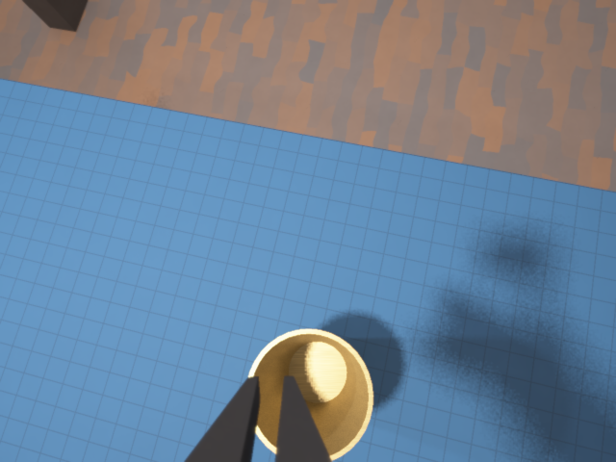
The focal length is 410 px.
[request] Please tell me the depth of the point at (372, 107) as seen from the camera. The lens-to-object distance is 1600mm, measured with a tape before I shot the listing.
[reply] 1600mm
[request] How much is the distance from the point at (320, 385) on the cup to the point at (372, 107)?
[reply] 1346mm
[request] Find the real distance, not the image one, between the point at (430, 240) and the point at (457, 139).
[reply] 1206mm
